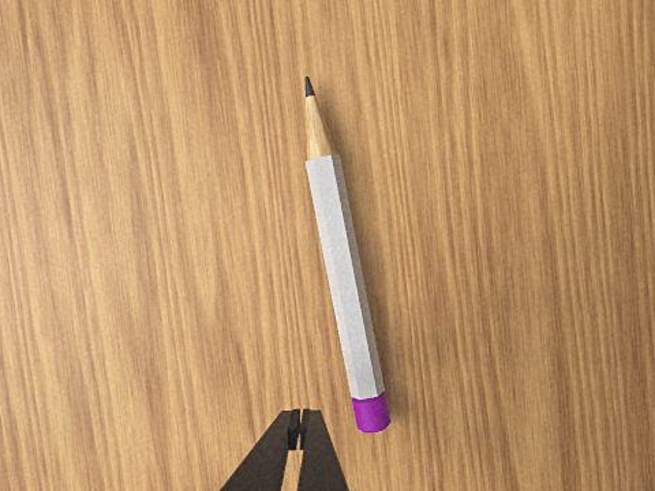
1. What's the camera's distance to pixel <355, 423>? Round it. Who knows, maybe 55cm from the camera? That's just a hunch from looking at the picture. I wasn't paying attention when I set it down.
Roughly 17cm from the viewpoint.
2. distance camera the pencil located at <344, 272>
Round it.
Close to 16cm.
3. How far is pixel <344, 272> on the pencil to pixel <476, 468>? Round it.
It comes to 7cm.
